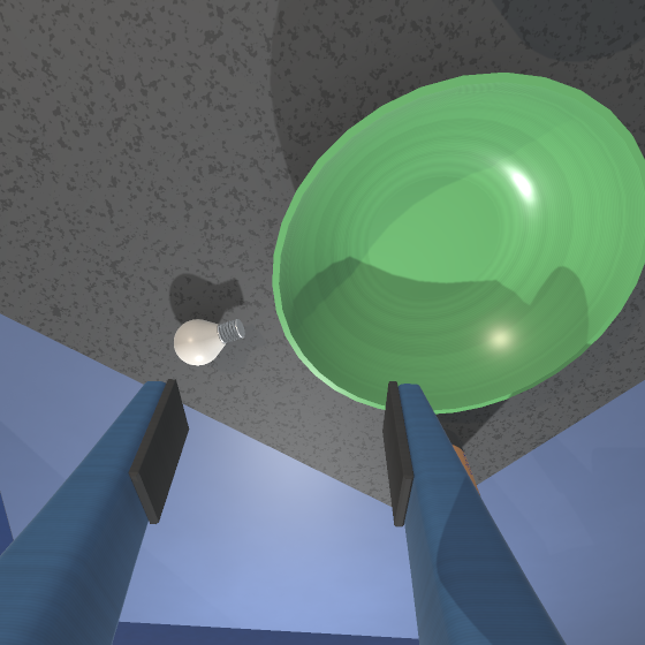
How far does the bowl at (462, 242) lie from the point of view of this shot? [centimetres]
24 cm.
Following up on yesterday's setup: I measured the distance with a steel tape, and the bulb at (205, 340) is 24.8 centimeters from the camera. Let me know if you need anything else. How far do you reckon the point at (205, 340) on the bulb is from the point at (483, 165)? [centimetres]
17.2 cm.
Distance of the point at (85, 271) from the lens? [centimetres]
24.6 cm.
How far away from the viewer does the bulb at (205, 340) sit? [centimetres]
24.8 cm.
